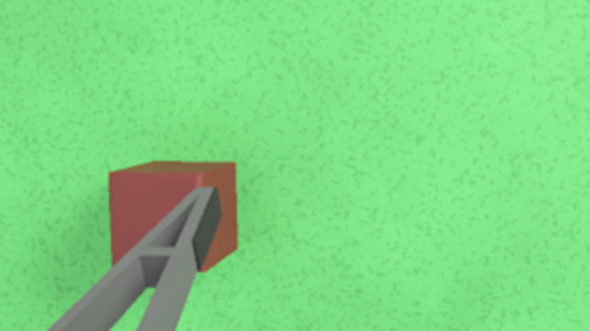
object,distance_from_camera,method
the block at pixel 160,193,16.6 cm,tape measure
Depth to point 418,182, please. The camera sees point 418,182 at a depth of 17.3 cm.
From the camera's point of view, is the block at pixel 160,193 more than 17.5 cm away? no
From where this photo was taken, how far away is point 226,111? Along the camera's viewing axis, point 226,111 is 18.5 cm out.
